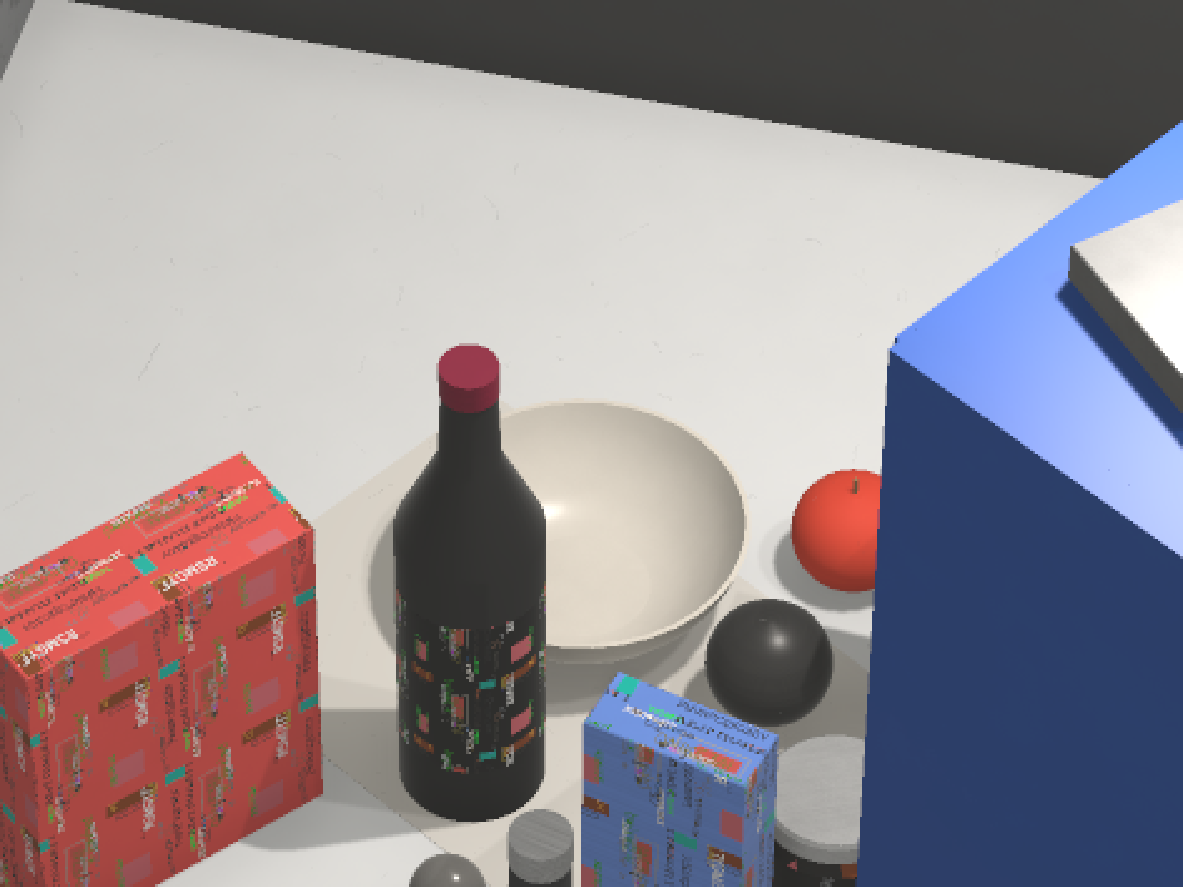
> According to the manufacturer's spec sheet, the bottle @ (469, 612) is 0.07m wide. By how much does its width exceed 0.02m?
0.05m.
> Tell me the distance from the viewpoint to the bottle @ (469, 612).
Around 3.11m.
